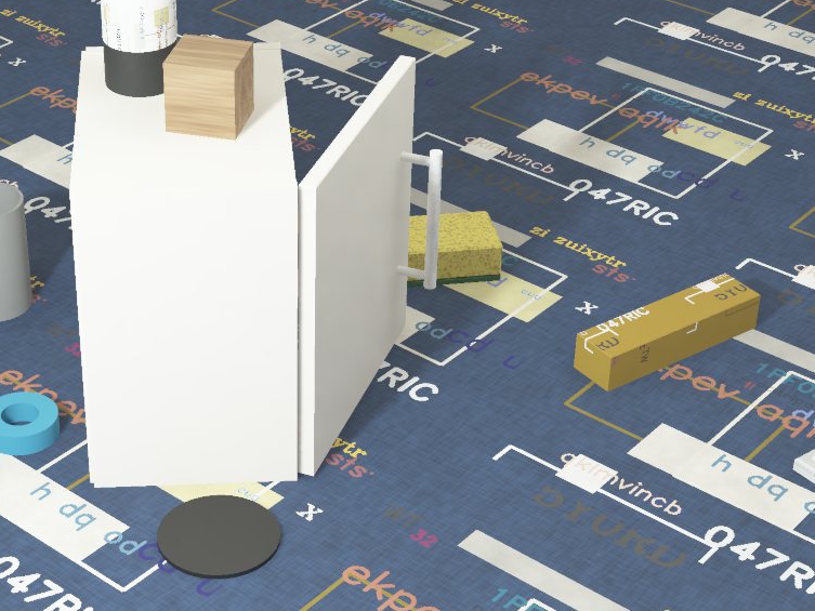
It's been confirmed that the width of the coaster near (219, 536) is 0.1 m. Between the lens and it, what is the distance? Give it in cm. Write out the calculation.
True size ≈ 10.0 cm, as given
Endpoints: (157, 537), (279, 537)
Size in the image = 279 - 157 = 122 px
Focal length ≈ 1890 px
Distance = focal length * true size / size in the image = 1890 * 10.0 / 122 = 154.9 cm
